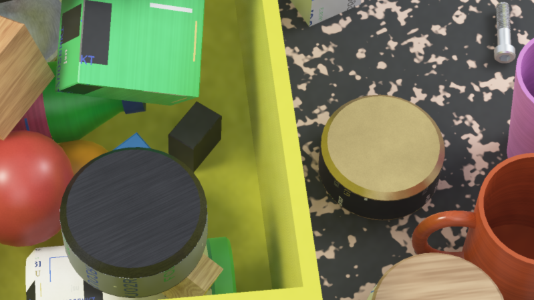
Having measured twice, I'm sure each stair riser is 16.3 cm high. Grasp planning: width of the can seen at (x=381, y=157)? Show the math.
Depth ≈ 105.1 cm
Endpoints: (320, 142), (440, 172)
Size in the image = sqrt((440 - 320)^2 + (172 - 142)^2) = 124 px
Focal length ≈ 1550 px
Physical size = depth * size in the image / focal length = 105.1 * 124 / 1550 = 8.4 cm
